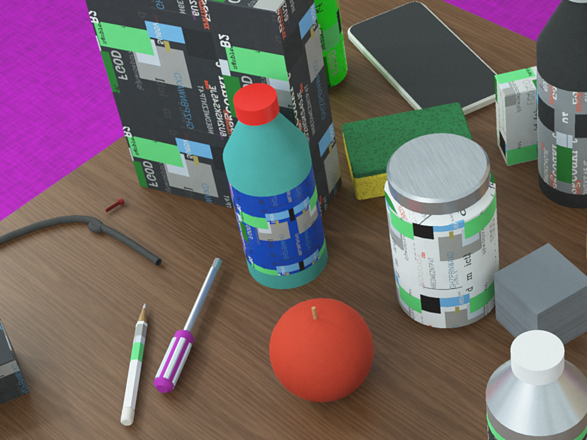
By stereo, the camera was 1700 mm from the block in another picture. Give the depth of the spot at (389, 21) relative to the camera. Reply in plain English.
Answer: Close to 1212 mm.
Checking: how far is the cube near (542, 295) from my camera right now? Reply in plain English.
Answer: Close to 899 mm.
